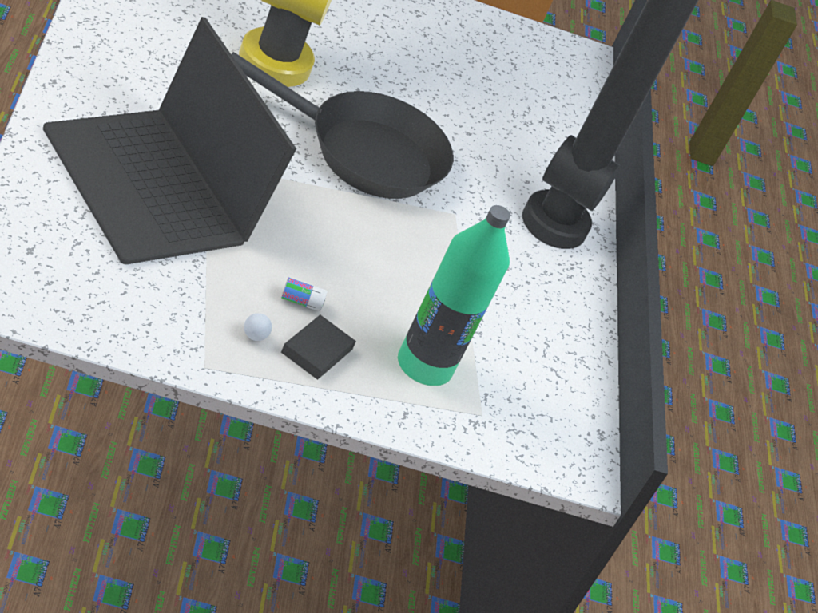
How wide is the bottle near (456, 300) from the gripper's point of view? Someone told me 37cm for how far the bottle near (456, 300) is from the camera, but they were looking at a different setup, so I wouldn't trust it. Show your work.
Distance ≈ 240.3 cm
Edges: (432, 280), (487, 307)
Size in the image = sqrt((487 - 432)^2 + (307 - 280)^2) = 61 px
Focal length ≈ 1710 px
True size = distance * size in the image / focal length = 240.3 * 61 / 1710 = 8.6 cm
